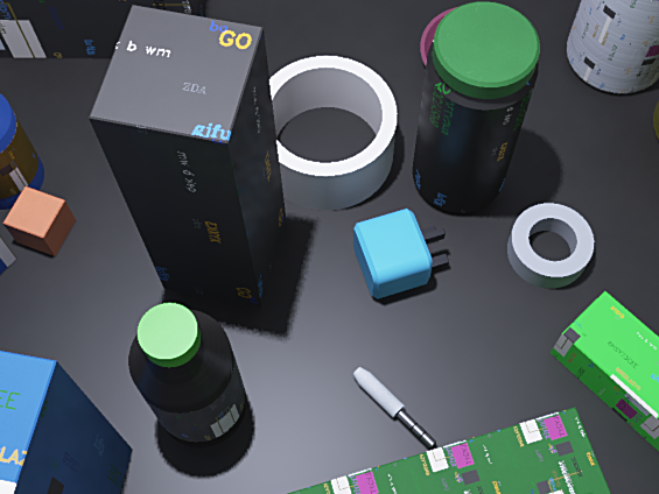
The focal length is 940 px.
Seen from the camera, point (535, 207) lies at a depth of 63 centimetres.
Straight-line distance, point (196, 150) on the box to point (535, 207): 27 centimetres.
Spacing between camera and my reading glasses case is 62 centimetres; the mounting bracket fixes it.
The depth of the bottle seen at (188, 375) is 49 centimetres.
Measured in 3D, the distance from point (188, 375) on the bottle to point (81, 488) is 8 centimetres.
